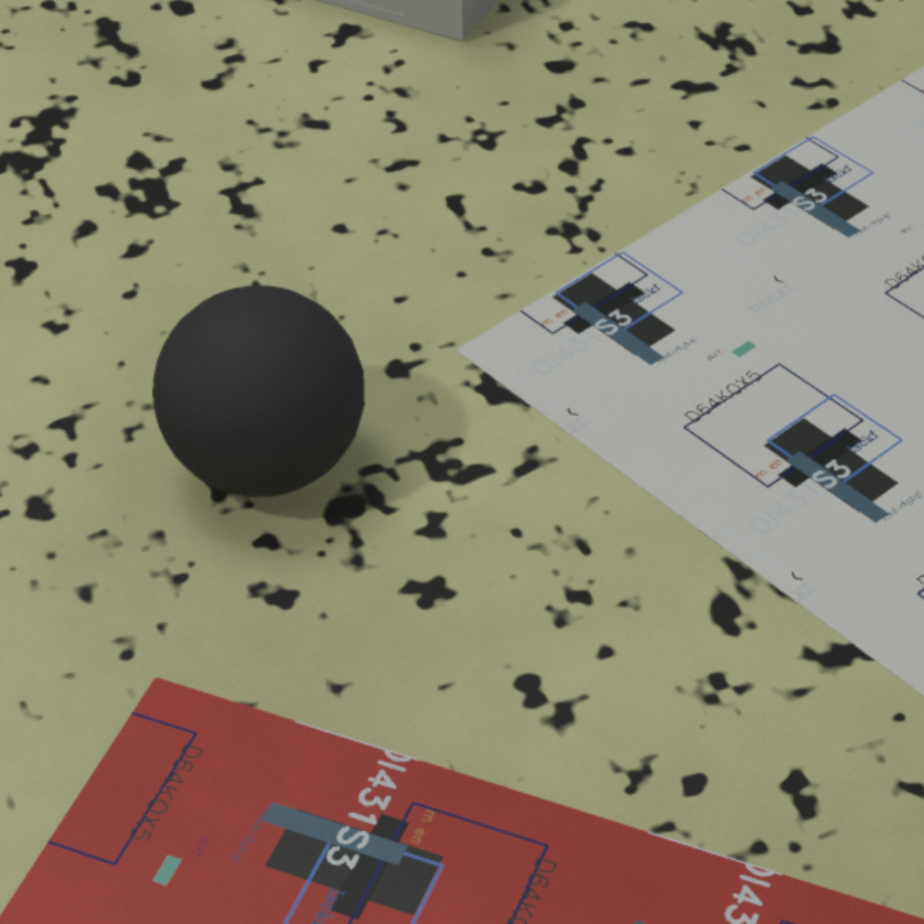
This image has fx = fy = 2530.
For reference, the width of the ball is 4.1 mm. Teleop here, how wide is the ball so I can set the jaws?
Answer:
That 4.1 mm doesn't fit this picture. I'd estimate 4.1 cm.
